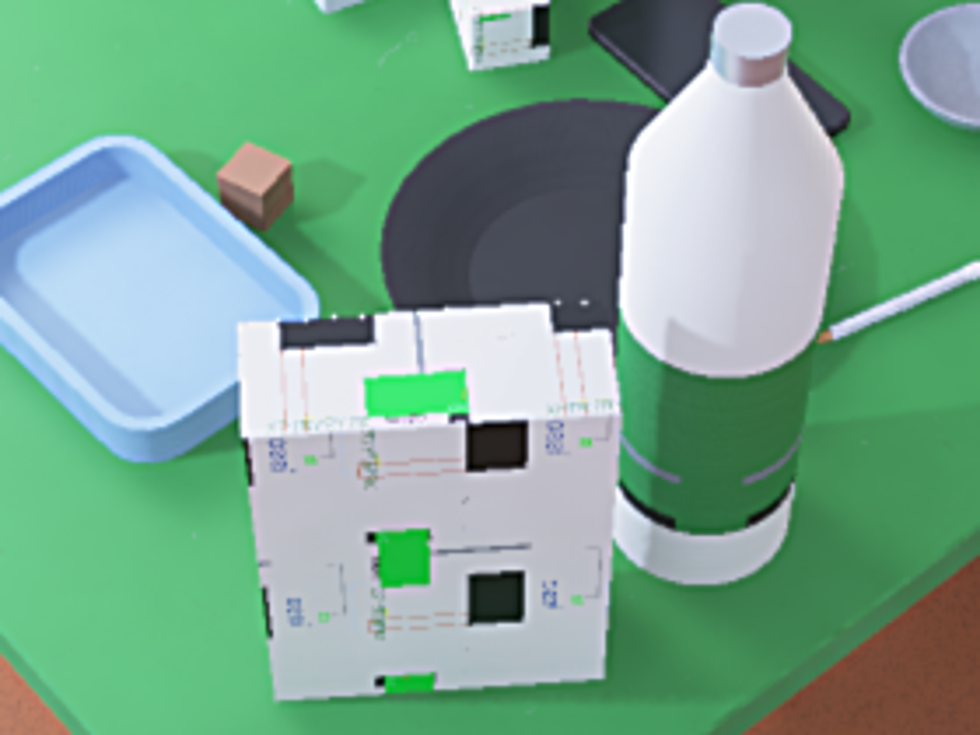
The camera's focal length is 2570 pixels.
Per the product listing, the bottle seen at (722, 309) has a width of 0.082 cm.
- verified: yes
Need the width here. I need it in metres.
Roughly 0.082 m. The 0.082 cm figure must have the wrong number or unit.
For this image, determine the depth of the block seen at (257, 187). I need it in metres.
~1.336 m
